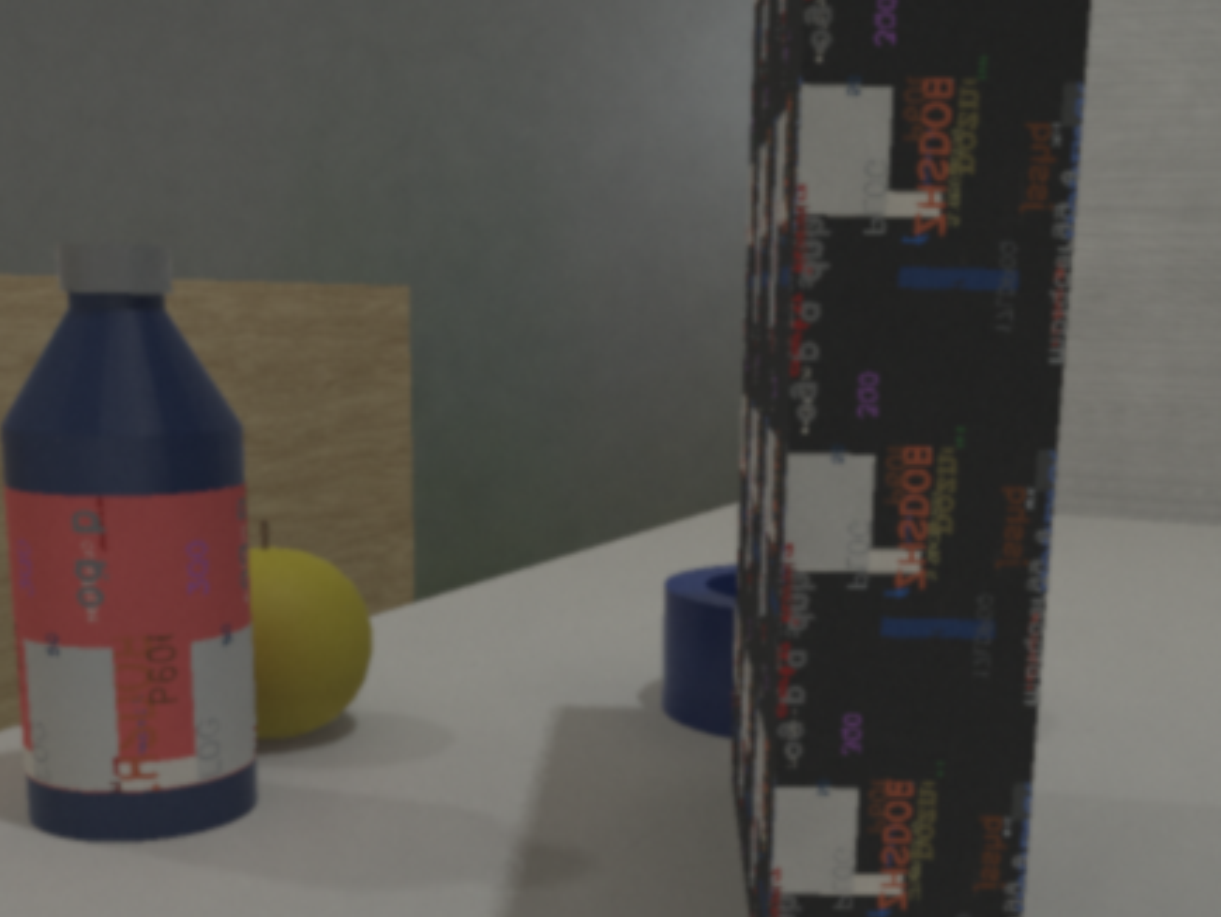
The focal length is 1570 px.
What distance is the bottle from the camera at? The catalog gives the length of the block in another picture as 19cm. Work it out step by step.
Actual span ≈ 16.4 cm
Opposite edges: (113, 246), (141, 839)
Span in the image = √((141 − 113)² + (839 − 246)²) = 594 px
Depth = focal length × actual span / span in the image = 1570 × 16.4 / 594 = 43.3 cm
